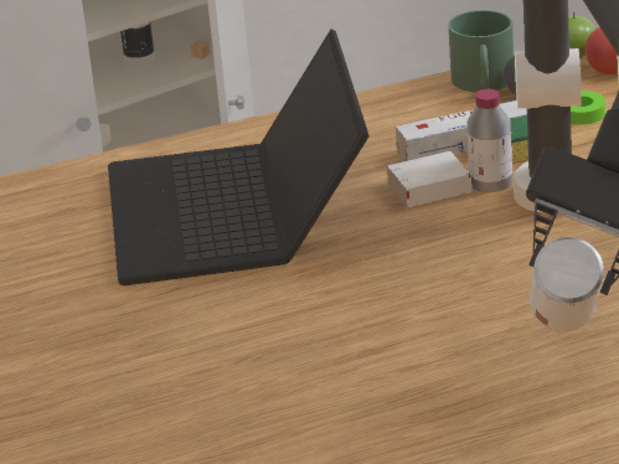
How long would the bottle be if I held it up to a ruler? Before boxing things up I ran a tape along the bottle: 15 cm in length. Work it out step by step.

Actual size ≈ 15.0 cm (your figure)
No estimate is needed, so the answer is 15.0 cm.
